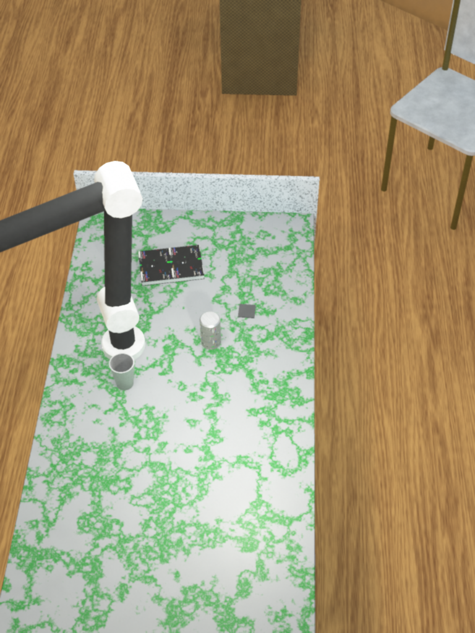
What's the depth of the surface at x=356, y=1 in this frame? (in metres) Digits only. 5.53
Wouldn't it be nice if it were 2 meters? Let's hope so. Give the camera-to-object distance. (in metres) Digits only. 5.53
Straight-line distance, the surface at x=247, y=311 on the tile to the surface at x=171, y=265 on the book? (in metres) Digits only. 0.33
